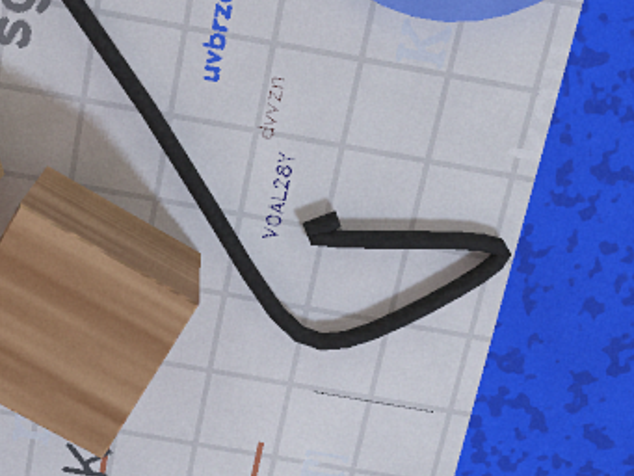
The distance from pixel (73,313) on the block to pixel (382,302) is 9.3 centimetres.
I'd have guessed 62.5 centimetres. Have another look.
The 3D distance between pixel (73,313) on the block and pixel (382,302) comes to 9.3 centimetres.
